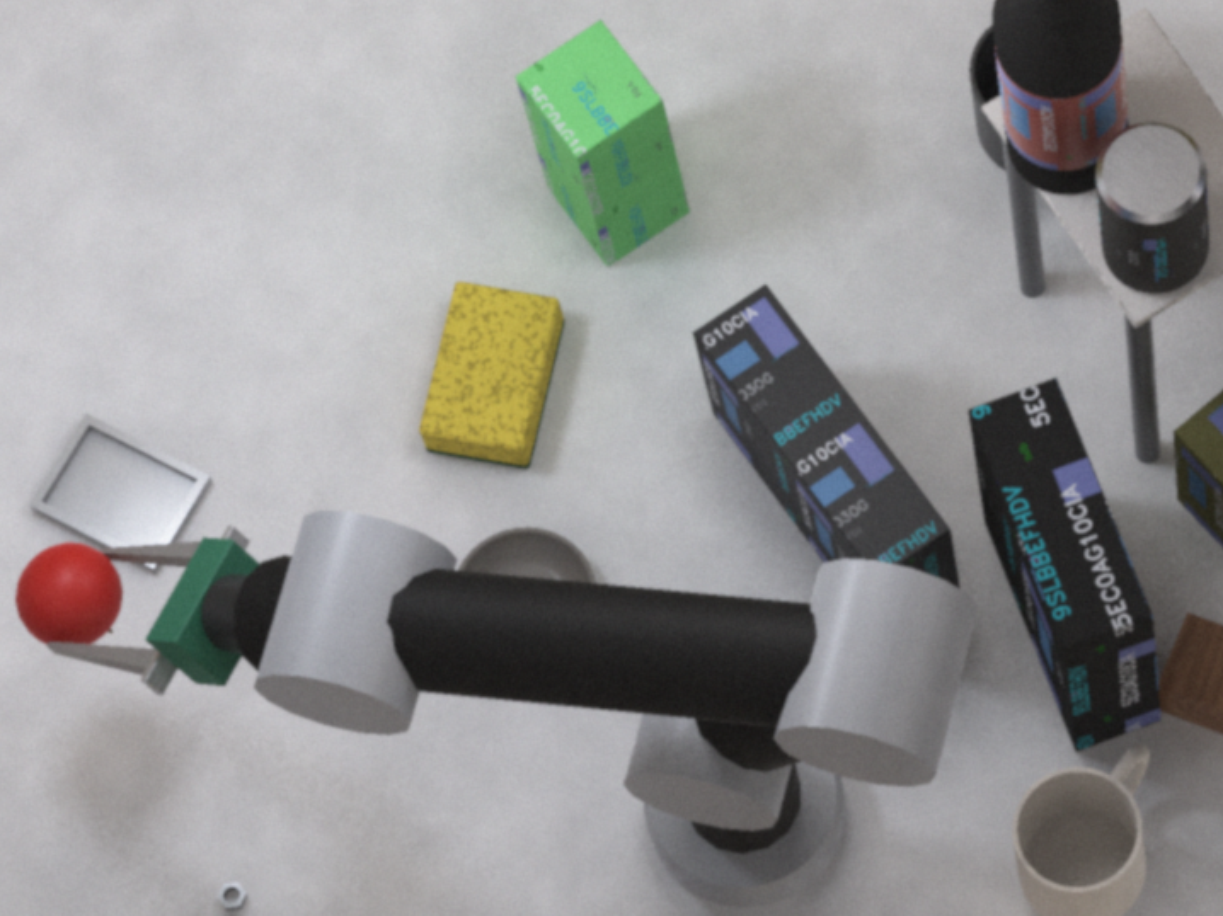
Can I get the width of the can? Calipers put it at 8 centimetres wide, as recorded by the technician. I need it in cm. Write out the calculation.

Physical size ≈ 8.0 cm, as given
So the width is 8.0 cm.
